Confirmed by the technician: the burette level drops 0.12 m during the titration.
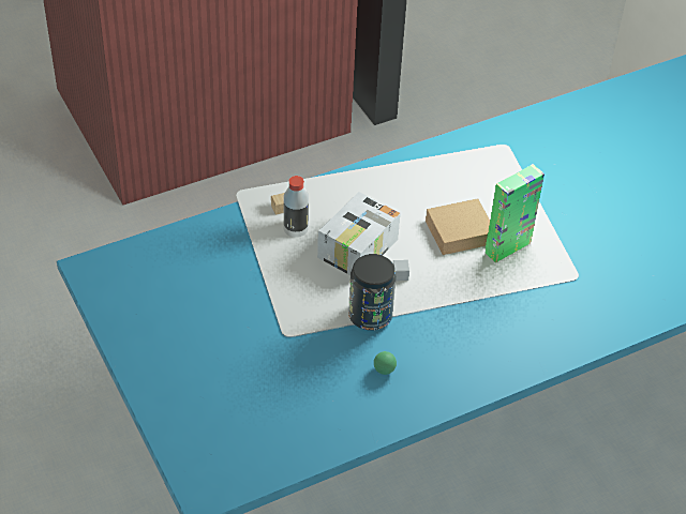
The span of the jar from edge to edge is 0.08 m.
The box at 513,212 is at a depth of 2.63 m.
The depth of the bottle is 2.68 m.
